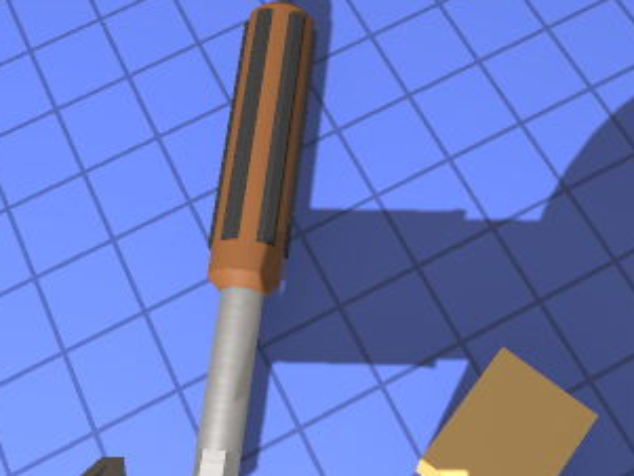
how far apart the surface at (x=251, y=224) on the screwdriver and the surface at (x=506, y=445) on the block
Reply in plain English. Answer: About 7 centimeters, straight-line.
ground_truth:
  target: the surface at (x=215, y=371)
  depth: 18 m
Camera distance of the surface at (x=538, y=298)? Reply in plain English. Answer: Estimated at 19 centimeters.
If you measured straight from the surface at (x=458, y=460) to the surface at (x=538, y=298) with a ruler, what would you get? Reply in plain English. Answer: They're about 6 centimeters apart.
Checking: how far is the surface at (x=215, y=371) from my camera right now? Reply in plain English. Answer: I think there's been a mix-up: it looks like 18 centimeters, not 18 m.
